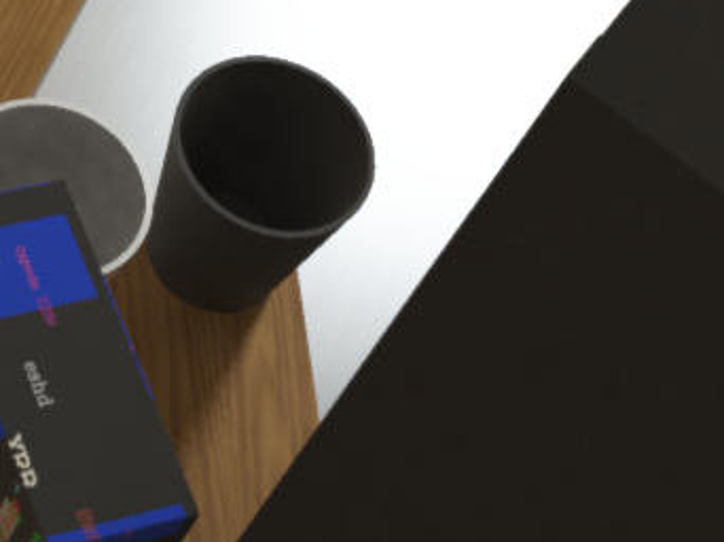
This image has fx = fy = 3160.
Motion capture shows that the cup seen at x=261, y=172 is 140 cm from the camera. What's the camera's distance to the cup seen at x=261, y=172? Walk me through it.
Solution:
Distance = 140.0 cm (your figure)
No estimate is needed, so the answer is 140.0 cm.
